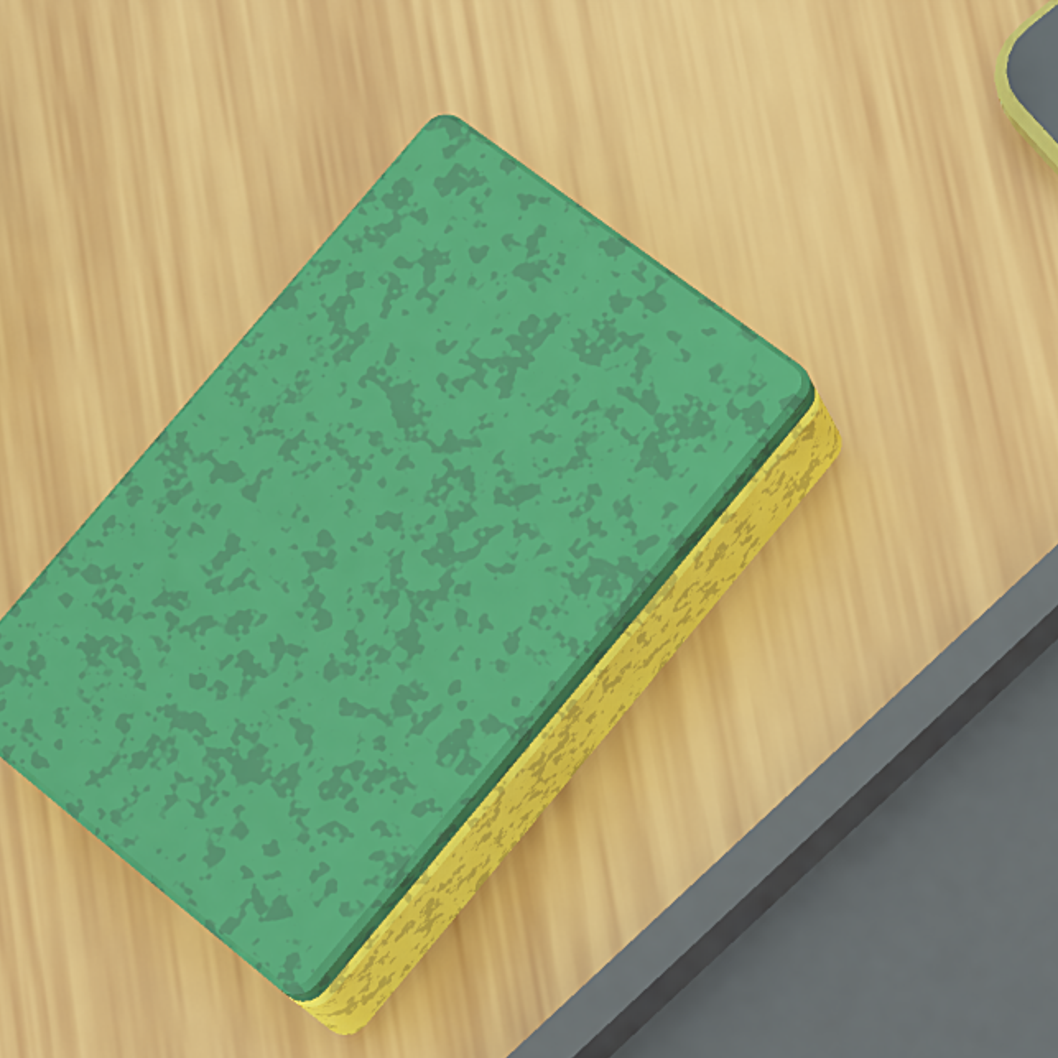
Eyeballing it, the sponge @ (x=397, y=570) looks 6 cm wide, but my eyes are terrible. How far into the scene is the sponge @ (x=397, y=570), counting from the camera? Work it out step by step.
Real size ≈ 7.7 cm
Opposite edges: (196, 392), (606, 732)
Apparent size = √((606 − 196)² + (732 − 392)²) = 533 px
Focal length ≈ 4550 px
Depth = focal length × real size ÷ apparent size = 4550 × 7.7 ÷ 533 = 65.7 cm
